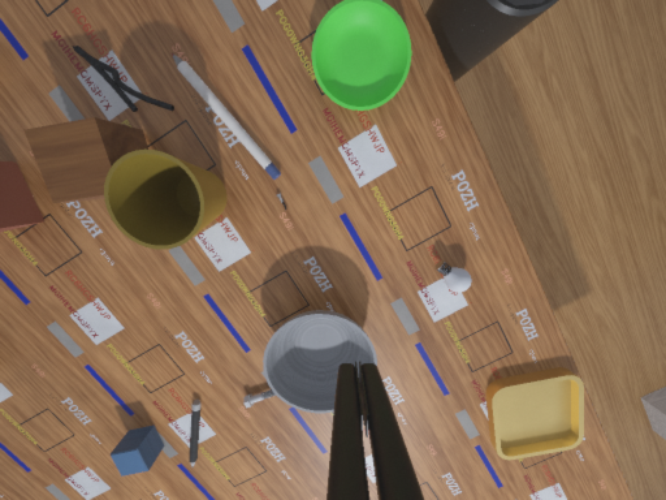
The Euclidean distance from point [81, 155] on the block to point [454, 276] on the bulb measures 338 mm.
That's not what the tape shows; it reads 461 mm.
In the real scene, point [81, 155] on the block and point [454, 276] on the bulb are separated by 461 mm, point to point.
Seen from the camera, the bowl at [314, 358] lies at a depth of 438 mm.
